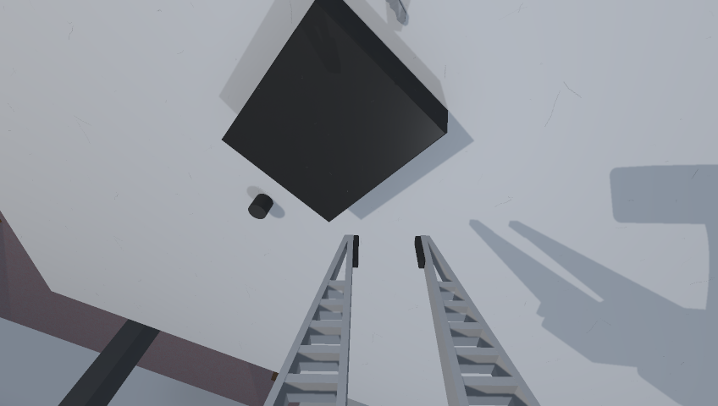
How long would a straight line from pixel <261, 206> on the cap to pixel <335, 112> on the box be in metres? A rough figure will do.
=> around 0.12 metres
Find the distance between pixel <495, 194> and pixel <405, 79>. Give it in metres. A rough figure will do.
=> around 0.1 metres
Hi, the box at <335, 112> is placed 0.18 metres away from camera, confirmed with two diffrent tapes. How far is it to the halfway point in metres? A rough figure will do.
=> 0.09 metres
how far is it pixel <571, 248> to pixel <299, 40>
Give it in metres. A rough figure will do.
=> around 0.23 metres
